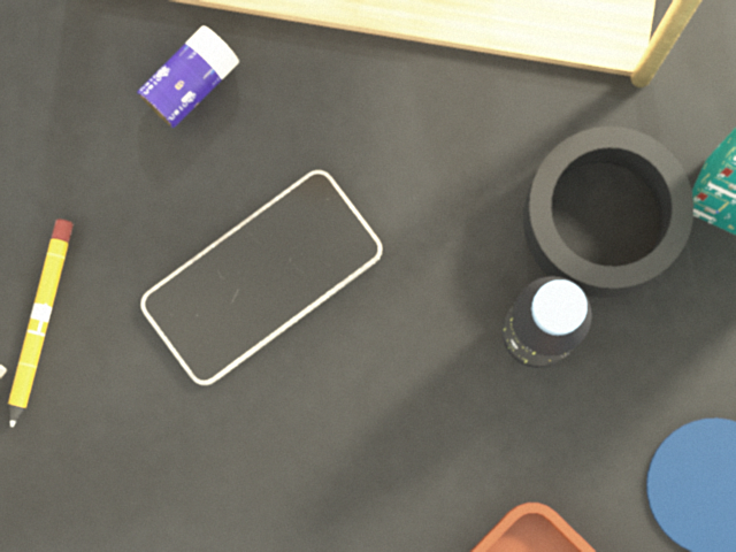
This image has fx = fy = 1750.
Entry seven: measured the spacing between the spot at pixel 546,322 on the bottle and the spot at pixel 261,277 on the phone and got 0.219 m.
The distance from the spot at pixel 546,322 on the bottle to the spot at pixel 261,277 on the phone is 0.219 m.
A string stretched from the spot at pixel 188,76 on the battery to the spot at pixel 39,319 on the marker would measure 0.183 m.
